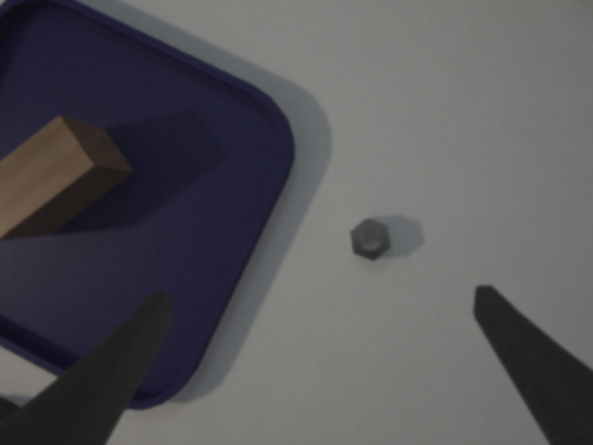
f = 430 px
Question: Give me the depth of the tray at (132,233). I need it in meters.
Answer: 0.243

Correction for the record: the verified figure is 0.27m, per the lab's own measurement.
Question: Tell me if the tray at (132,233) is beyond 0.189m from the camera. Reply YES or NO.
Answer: YES

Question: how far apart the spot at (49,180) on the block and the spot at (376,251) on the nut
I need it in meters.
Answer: 0.178

